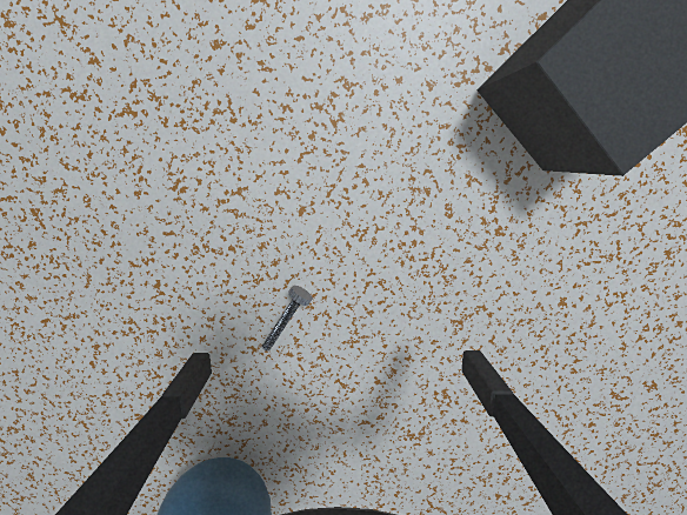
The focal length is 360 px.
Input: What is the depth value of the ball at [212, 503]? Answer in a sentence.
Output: I'd estimate 7.7 in.
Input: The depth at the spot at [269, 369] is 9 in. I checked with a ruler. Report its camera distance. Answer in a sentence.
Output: The depth is 9 in.
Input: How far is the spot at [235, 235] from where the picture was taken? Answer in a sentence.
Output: It's 8 in away.
